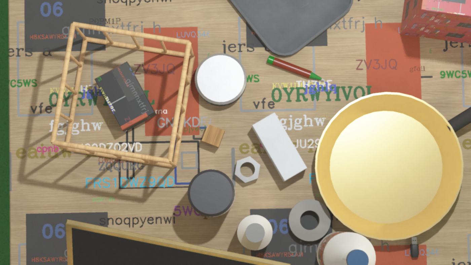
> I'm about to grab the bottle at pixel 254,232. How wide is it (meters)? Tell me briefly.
0.06 m
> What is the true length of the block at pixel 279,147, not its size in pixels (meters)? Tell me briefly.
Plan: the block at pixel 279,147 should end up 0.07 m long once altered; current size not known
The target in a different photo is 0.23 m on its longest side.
I'd put the block at pixel 279,147 at 0.1 m.
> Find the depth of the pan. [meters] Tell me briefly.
It's roughly 1.98 m from the lens.
